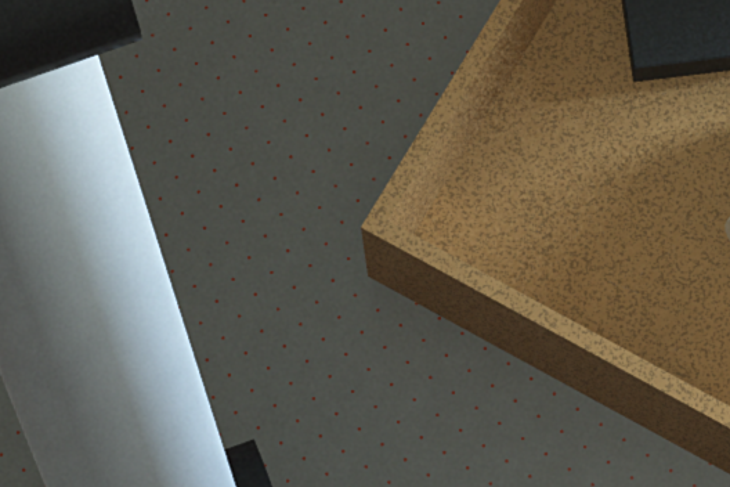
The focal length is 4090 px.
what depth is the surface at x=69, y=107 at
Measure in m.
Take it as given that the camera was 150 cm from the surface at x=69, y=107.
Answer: 1.5 meters
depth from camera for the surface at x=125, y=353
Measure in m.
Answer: 1.63 meters
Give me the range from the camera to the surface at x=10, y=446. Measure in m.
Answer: 2.06 meters
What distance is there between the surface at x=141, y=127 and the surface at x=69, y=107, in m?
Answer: 0.61 meters
